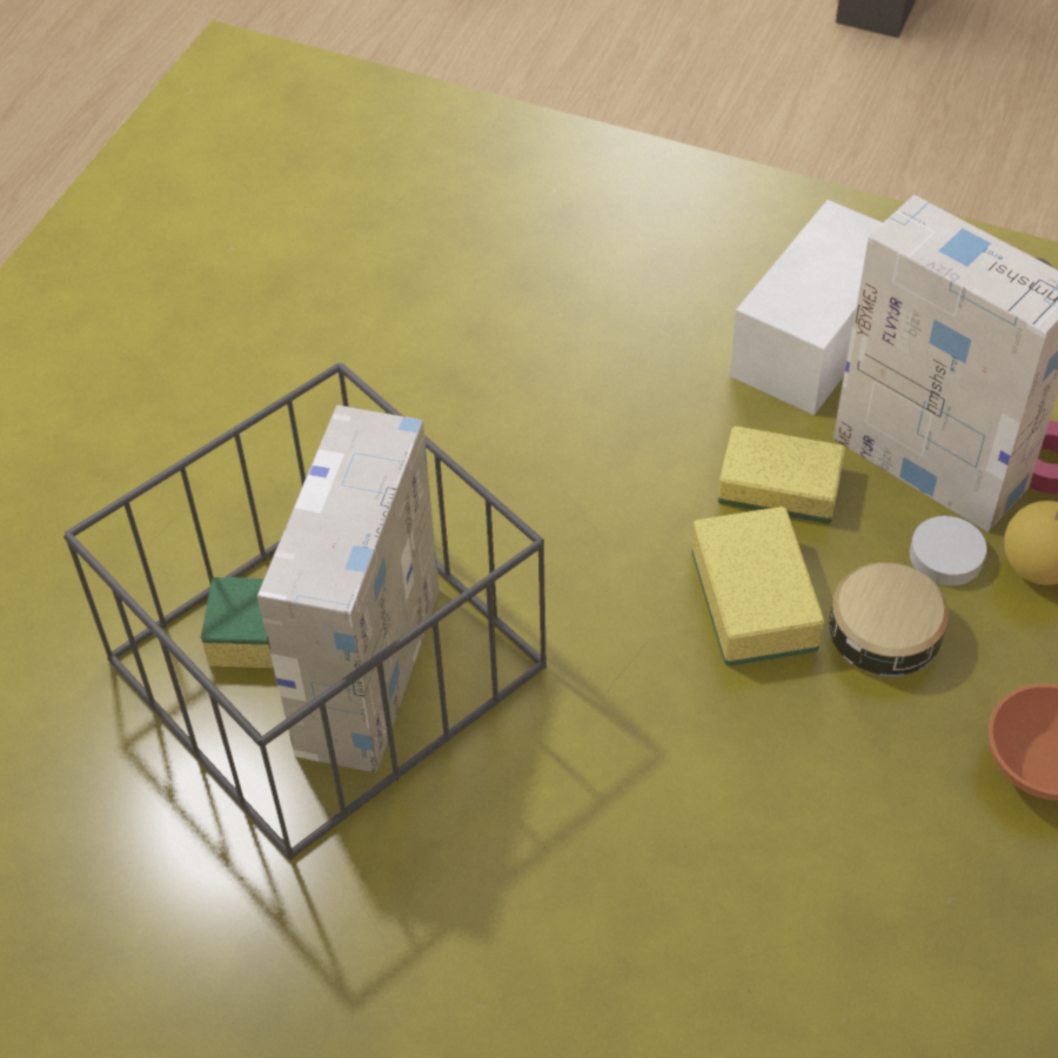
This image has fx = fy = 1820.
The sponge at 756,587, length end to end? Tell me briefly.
The span of the sponge at 756,587 along its longest direction is 0.12 meters.

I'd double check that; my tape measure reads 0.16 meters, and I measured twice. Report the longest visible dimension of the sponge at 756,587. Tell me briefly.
The longest visible dimension of the sponge at 756,587 is 0.16 meters.

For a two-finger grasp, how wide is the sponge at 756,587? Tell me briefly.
The sponge at 756,587 has a width of 0.11 meters.

